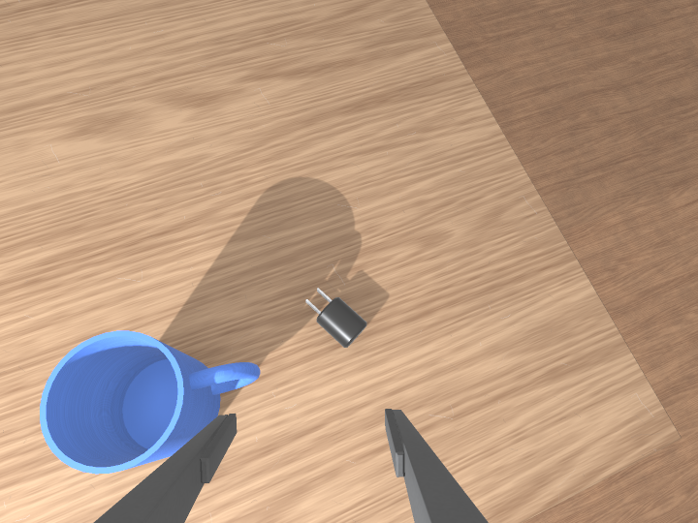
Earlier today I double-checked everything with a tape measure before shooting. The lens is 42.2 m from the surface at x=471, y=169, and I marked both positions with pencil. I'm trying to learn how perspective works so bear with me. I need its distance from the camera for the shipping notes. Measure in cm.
Roughly 42.2 centimeters. The 42.2 m figure must have the wrong number or unit.
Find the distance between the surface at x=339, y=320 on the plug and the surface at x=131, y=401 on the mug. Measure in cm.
16.3 centimeters.
